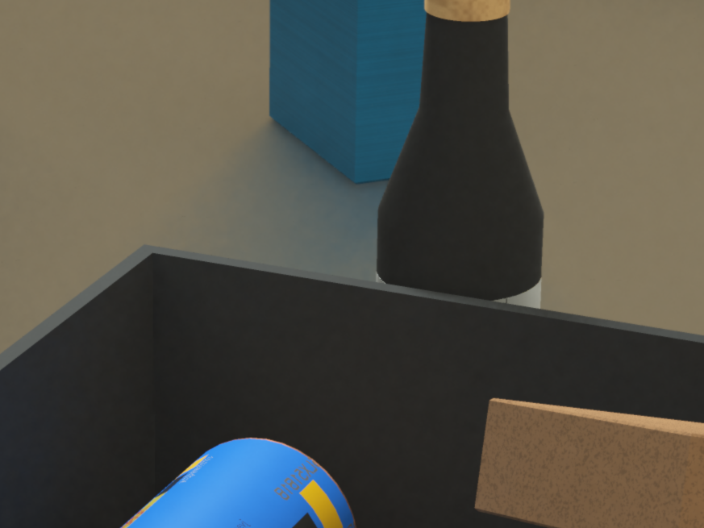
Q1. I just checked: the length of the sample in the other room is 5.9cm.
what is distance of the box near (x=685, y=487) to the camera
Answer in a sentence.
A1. Relative to the camera, the box near (x=685, y=487) sits at a depth of 79.7cm.

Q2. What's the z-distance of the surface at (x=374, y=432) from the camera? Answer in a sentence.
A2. Measured from the camera, the surface at (x=374, y=432) is 105.8cm away.

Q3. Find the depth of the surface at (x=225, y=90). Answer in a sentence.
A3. The z-distance from the camera to the surface at (x=225, y=90) is 385.8cm.

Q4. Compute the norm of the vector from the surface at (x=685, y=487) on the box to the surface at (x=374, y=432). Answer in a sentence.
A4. The direct distance between the surface at (x=685, y=487) on the box and the surface at (x=374, y=432) works out to 27.3cm.

